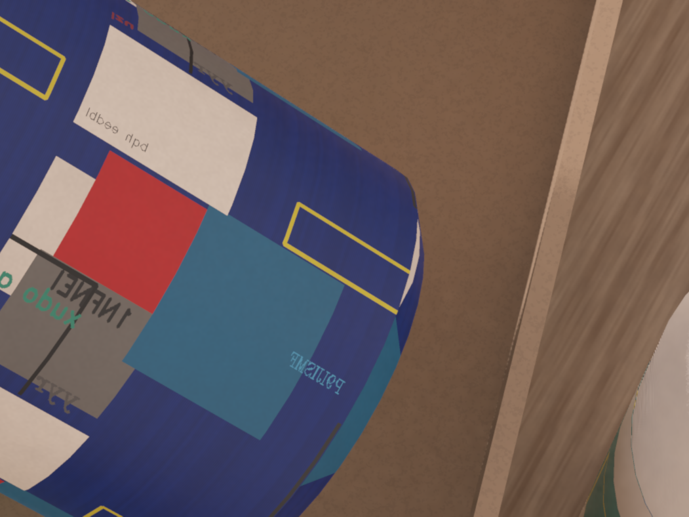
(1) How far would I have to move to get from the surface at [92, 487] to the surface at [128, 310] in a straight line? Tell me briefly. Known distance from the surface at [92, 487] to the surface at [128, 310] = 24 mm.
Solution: The straight-line distance between the surface at [92, 487] and the surface at [128, 310] is 24 mm.
